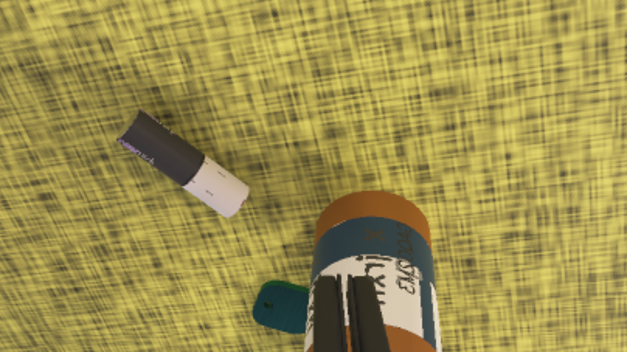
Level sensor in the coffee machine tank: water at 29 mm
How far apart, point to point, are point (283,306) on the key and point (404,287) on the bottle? 86 mm
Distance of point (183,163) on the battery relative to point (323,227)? 57 mm
